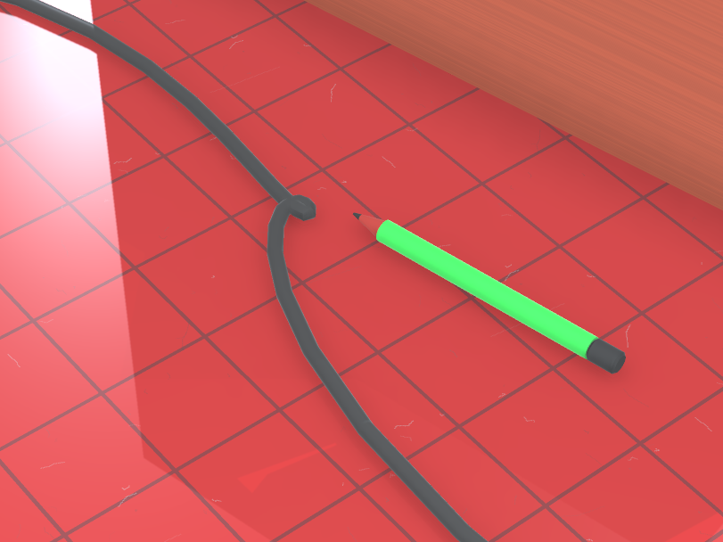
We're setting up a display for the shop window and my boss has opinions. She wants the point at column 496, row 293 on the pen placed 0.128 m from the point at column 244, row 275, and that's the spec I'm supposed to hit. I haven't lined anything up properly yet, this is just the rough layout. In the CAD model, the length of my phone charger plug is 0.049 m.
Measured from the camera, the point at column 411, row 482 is 0.697 m away.
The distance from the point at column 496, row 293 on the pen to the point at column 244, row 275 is 0.096 m.
